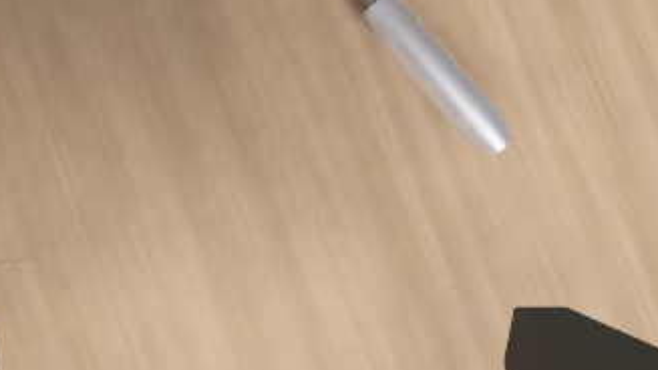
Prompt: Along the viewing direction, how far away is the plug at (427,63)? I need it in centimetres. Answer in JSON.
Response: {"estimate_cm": 16.7}

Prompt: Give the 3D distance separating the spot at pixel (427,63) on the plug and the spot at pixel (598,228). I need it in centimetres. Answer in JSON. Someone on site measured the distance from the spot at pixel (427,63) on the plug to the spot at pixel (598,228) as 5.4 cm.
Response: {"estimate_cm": 5.4}

